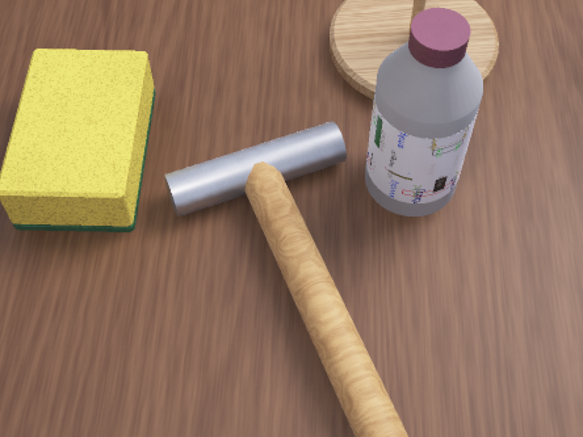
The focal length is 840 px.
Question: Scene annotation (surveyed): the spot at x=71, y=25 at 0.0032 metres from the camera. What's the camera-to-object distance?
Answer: That 0.0032 metres doesn't fit this picture. I'd estimate 0.603 metres.

